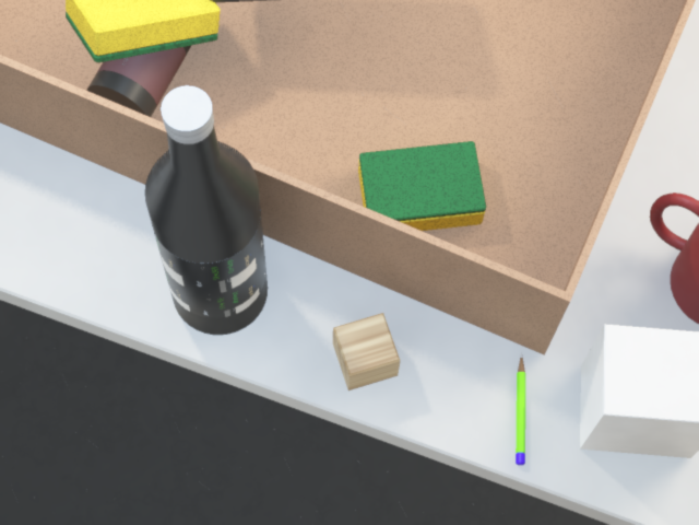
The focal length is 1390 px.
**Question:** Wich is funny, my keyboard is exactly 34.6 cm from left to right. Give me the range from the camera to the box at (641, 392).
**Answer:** 97.9 cm

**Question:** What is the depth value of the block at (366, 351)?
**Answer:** 104.5 cm

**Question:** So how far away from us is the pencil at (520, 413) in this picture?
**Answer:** 106.4 cm

